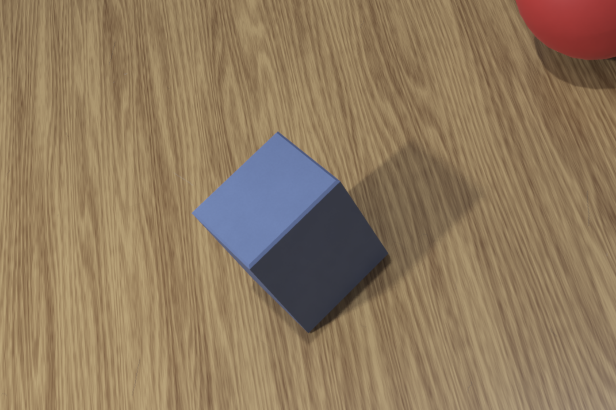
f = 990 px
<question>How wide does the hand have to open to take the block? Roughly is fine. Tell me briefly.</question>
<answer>Something like 6cm.</answer>
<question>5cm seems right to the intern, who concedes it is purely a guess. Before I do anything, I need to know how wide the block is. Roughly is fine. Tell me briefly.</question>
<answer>6cm wide.</answer>
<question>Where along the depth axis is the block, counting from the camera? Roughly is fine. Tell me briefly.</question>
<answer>45cm or so.</answer>
